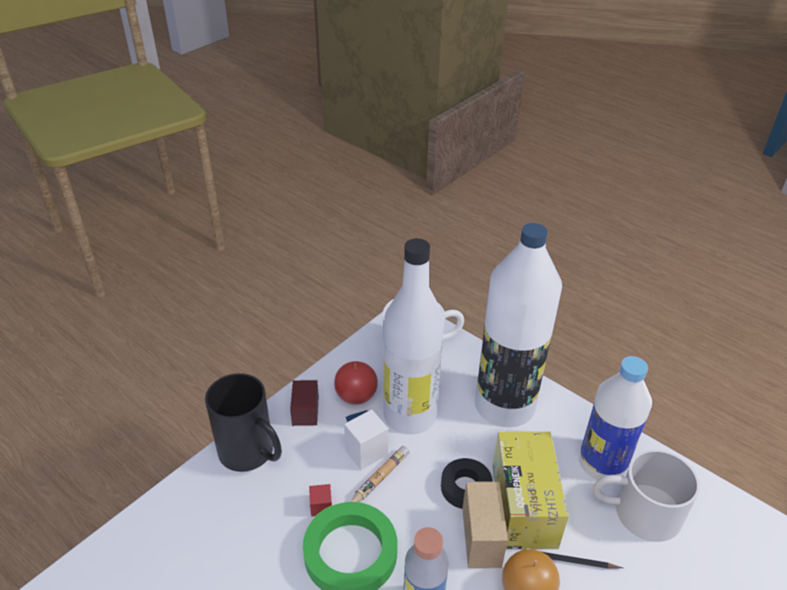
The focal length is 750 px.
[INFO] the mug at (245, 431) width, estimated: 0.072 metres
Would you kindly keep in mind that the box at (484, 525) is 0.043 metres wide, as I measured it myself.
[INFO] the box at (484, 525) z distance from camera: 0.789 metres
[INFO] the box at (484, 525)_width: 0.043 metres
